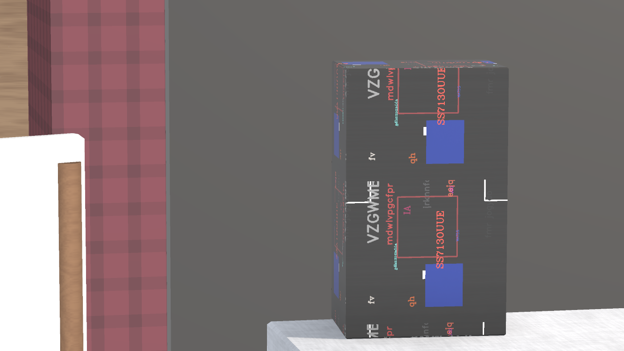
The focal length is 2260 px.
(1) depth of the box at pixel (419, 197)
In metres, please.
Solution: 1.27
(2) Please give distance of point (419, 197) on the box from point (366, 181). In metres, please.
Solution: 0.03
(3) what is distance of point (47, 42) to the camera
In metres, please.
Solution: 3.43
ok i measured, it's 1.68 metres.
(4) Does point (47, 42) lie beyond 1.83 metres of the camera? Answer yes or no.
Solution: no
